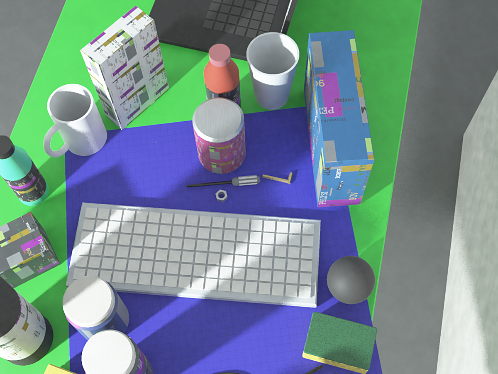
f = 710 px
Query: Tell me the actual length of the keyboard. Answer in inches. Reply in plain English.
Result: That's around 14.1 inches.
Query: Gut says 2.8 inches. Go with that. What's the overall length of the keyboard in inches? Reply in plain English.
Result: About 14.1 inches.
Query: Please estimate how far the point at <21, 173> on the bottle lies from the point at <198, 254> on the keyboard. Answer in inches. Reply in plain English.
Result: Roughly 10.8 inches in a straight line.
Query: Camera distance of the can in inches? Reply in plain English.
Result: I'd estimate 39.6 inches.
